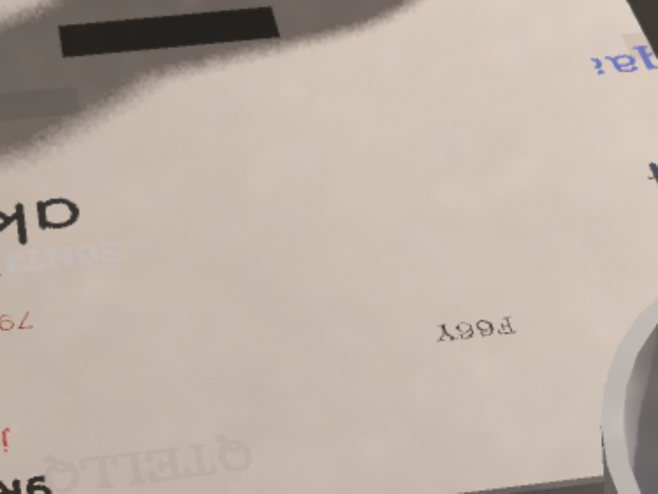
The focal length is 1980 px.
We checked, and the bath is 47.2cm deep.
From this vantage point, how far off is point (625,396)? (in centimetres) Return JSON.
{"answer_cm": 27.7}
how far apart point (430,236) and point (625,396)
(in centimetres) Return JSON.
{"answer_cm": 11.7}
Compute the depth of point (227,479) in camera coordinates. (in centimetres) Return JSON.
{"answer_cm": 34.1}
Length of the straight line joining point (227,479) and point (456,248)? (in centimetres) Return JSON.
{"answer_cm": 7.4}
